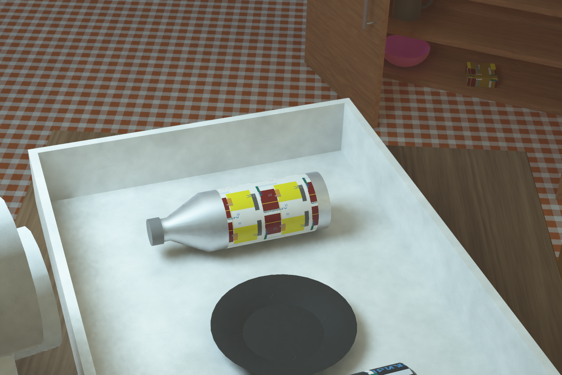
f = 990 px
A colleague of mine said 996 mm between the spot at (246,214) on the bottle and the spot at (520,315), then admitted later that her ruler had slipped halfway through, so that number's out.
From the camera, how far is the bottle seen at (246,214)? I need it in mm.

1080 mm

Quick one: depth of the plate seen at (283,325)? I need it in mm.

1015 mm

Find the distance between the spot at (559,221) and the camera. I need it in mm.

2170 mm

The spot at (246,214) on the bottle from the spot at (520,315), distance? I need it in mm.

311 mm

